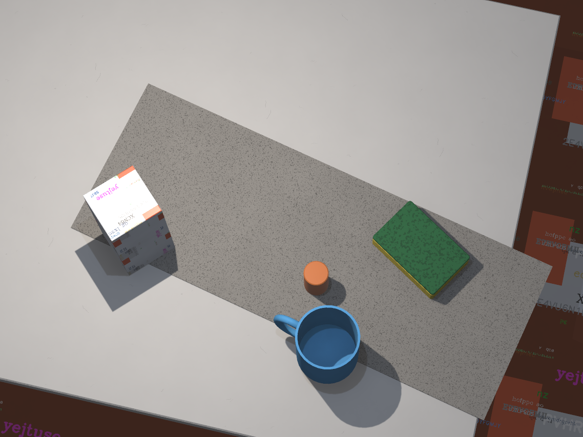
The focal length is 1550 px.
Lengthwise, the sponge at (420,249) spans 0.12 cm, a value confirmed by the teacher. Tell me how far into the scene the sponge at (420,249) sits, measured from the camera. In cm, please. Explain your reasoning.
0.12 cm can't be right, so I'll go by the picture.
True size ≈ 11.5 cm
Endpoints: (389, 220), (451, 279)
Size in the image = sqrt((451 - 389)^2 + (279 - 220)^2) = 86 px
Depth = focal length * true size / size in the image = 1550 * 11.5 / 86 = 207.3 cm
